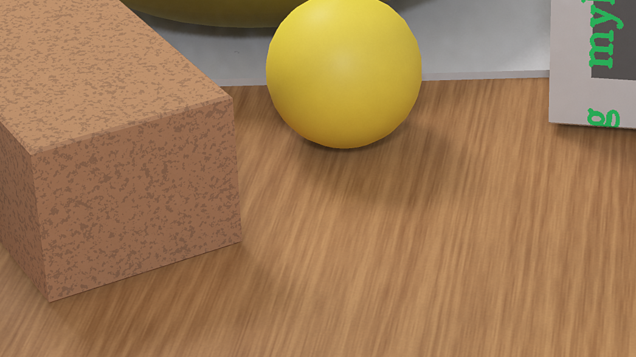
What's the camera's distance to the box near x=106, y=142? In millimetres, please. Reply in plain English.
Approximately 477 millimetres.

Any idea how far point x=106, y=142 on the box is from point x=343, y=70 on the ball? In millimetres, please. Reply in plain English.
79 millimetres

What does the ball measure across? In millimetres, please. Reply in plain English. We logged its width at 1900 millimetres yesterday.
1900 millimetres can't be right. It looks like about 43 millimetres.

